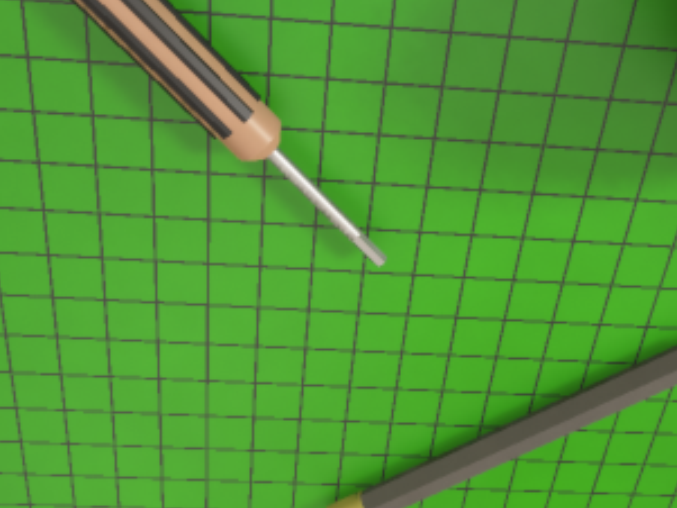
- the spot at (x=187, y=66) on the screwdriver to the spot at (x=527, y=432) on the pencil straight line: 13.5 centimeters
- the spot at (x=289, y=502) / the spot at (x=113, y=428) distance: 5.6 centimeters
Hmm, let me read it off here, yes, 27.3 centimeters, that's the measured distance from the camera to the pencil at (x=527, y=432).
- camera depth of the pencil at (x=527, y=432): 27.3 centimeters
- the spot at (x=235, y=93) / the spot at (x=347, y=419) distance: 11.1 centimeters
